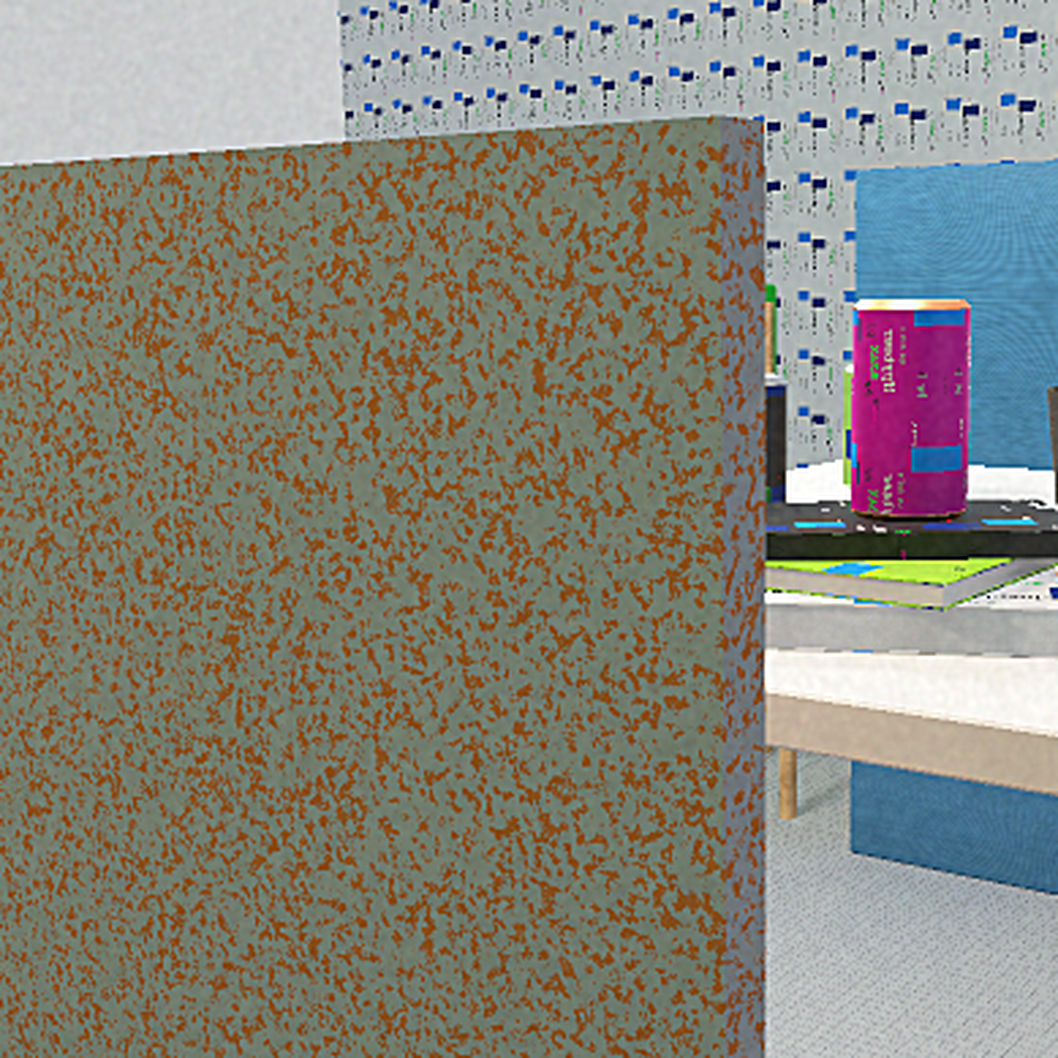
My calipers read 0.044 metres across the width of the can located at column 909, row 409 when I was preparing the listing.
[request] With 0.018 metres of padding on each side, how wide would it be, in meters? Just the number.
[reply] 0.08
